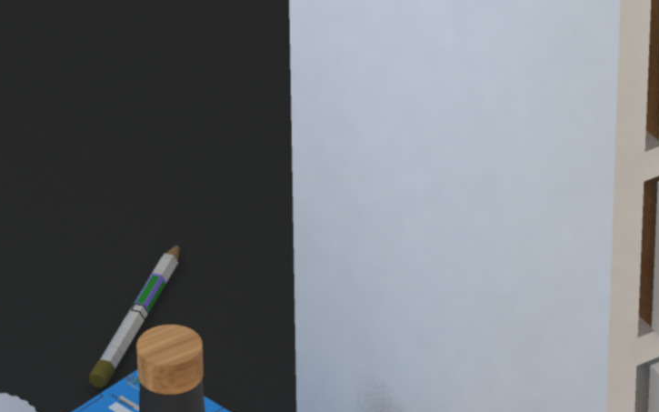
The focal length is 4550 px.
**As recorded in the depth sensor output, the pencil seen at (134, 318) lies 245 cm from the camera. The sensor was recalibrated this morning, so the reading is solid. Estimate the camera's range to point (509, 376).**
Point (509, 376) has a depth from the camera of 203 cm.

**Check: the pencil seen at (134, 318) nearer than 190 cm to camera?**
No

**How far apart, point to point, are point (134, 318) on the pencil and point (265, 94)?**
The distance from point (134, 318) on the pencil to point (265, 94) is 23 cm.

